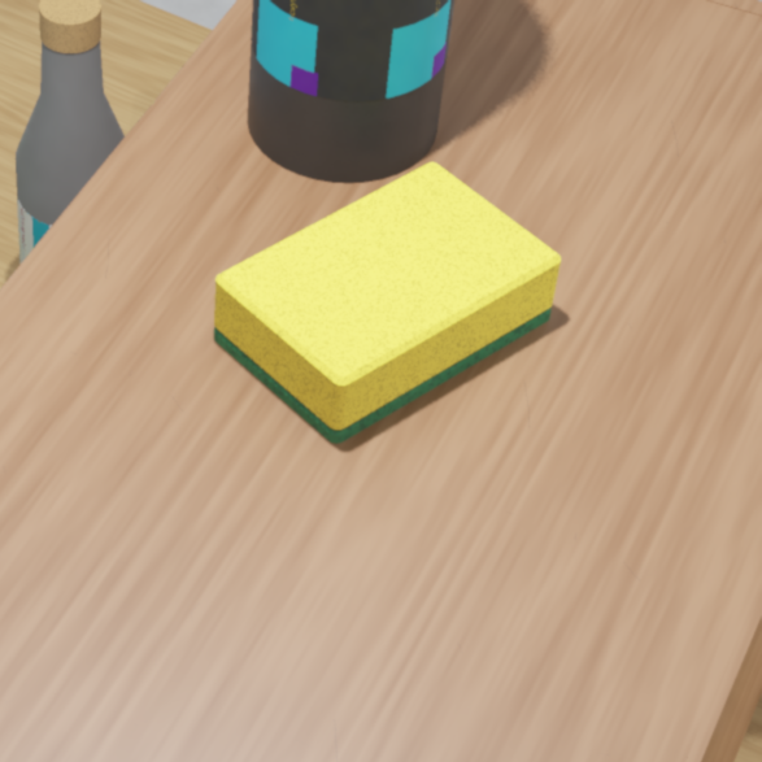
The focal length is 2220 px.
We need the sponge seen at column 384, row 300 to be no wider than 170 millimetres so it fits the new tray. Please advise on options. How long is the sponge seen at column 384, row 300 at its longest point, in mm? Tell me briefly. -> Around 110 millimetres, longest side.
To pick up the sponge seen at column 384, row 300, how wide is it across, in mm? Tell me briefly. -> 74 millimetres or so.
